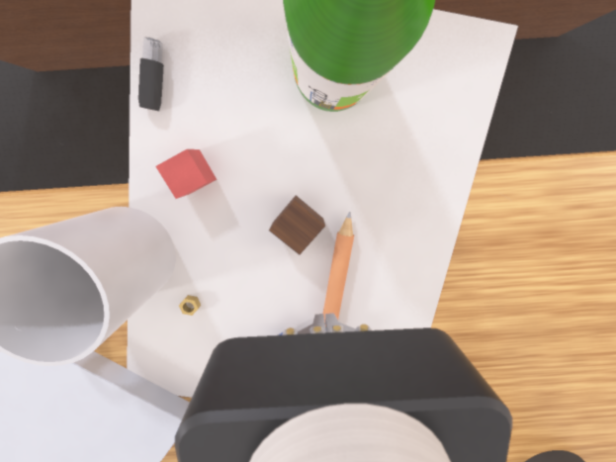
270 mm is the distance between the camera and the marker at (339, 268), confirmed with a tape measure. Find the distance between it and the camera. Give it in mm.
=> 270 mm
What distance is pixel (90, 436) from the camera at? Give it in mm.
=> Roughly 306 mm
